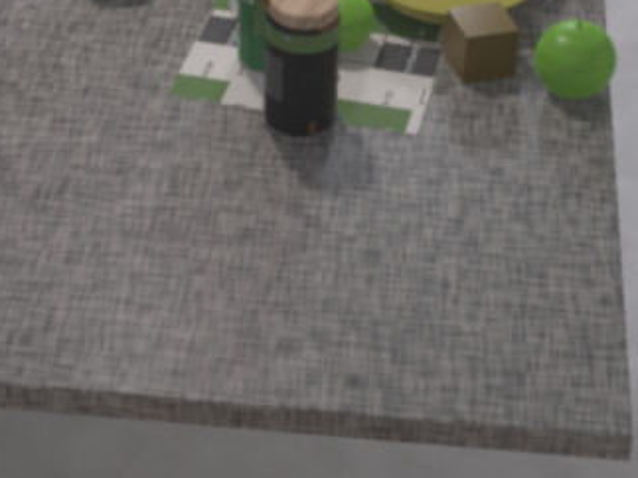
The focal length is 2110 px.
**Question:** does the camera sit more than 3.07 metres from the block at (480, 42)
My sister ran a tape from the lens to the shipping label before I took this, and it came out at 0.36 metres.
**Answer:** No

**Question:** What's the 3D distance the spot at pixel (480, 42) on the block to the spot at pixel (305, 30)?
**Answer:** Approx. 0.22 metres

